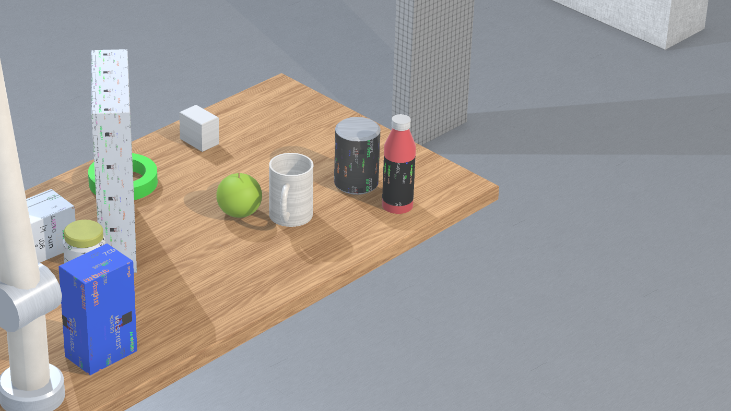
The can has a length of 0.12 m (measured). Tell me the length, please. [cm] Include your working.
True size ≈ 12.0 cm (from the question)
No estimate is needed, so the answer is 12.0 cm.
